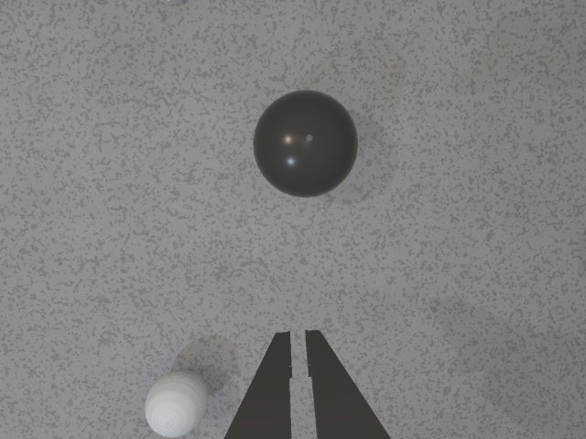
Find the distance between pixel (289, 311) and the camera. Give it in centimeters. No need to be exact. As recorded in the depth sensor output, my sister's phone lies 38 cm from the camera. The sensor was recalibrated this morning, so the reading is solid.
26 cm.
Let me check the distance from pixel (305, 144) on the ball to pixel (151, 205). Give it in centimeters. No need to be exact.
13 cm.
